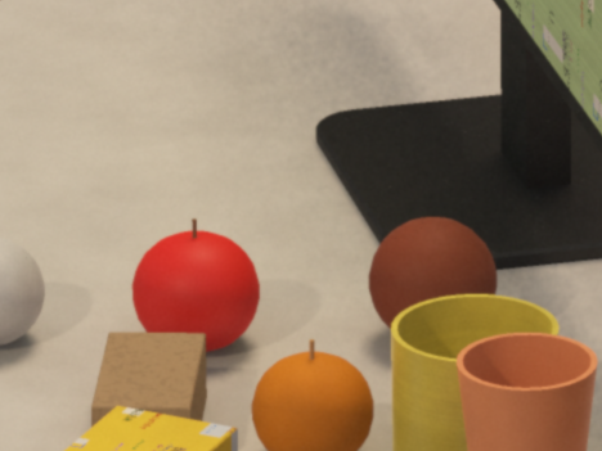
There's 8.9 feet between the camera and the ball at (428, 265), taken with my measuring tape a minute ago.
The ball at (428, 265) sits 8.9 feet from the camera.
